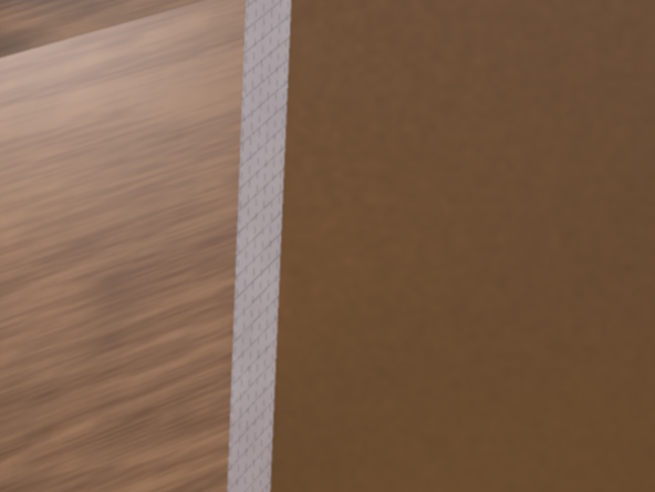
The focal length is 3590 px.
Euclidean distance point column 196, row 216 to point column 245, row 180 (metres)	1.4
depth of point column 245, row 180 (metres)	3.33
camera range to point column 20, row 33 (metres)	1.82
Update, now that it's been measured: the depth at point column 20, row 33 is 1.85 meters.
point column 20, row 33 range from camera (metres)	1.85
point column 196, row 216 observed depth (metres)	1.96
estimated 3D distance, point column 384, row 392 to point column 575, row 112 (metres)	1.19
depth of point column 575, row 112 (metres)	5.91
